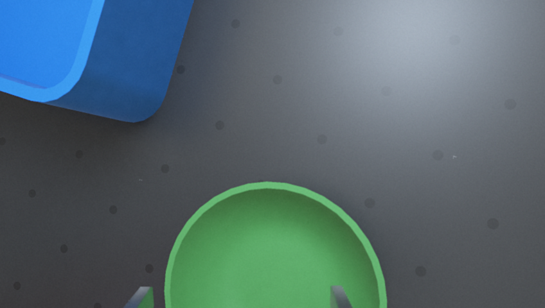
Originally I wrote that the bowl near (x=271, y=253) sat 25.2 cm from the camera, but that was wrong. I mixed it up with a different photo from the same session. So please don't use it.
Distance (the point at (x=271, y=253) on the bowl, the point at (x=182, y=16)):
14 cm
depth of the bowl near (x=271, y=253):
22.2 cm
